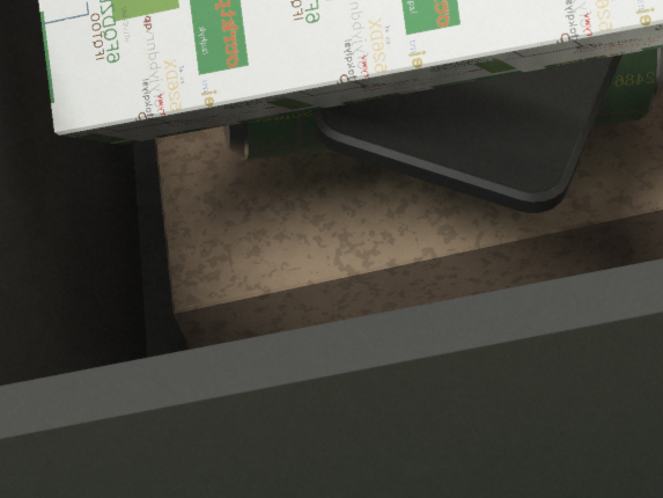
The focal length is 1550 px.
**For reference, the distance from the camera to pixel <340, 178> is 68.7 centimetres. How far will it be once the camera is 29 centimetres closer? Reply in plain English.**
It works out to 39.7 centimetres.

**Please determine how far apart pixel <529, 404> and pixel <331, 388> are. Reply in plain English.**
Pixel <529, 404> and pixel <331, 388> are 5.9 centimetres apart.

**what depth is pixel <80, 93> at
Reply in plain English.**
Pixel <80, 93> is at a depth of 55.7 centimetres.

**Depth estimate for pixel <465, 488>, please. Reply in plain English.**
Pixel <465, 488> has a depth from the camera of 46.1 centimetres.

